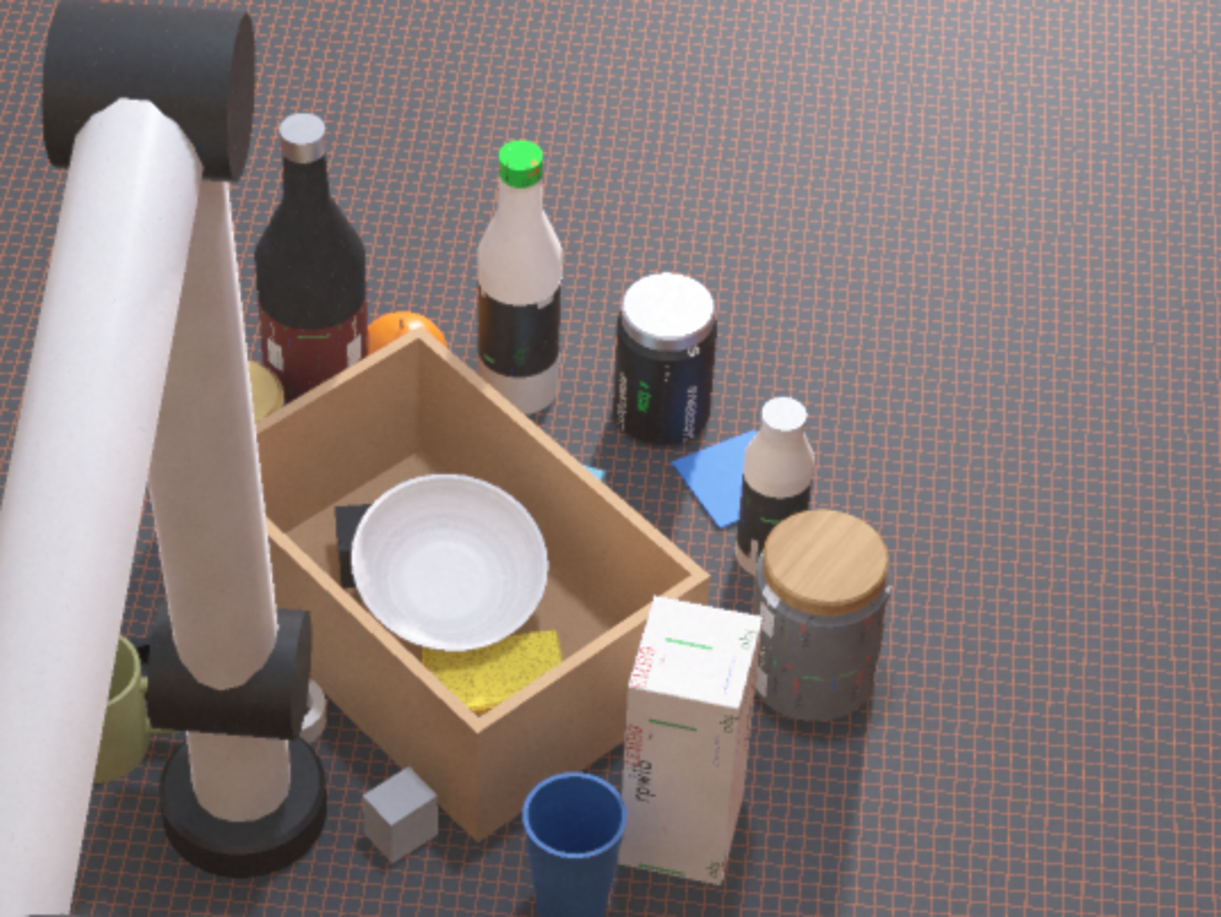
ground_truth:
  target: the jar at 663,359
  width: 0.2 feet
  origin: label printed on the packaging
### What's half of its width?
Going by the figure you gave, it's 0.1 feet.

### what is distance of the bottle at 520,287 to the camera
6.3 feet from the camera.

